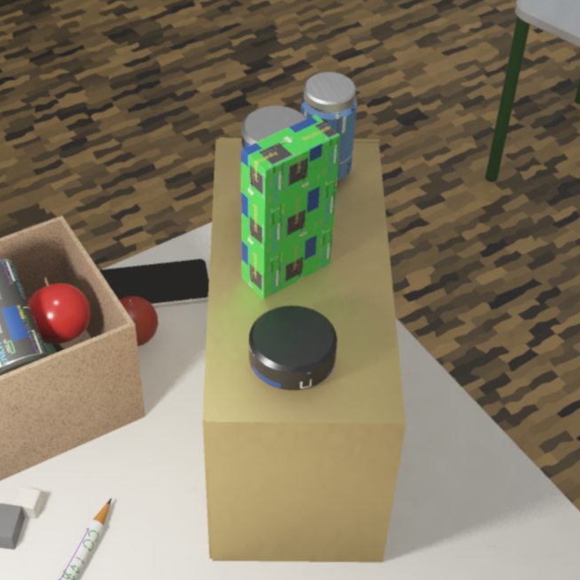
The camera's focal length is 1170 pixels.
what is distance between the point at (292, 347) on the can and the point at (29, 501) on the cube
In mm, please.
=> 391
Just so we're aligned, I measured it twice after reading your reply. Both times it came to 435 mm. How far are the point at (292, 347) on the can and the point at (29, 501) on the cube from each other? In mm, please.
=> 435
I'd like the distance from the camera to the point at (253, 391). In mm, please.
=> 1245
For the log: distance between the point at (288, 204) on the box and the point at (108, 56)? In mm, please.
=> 2182
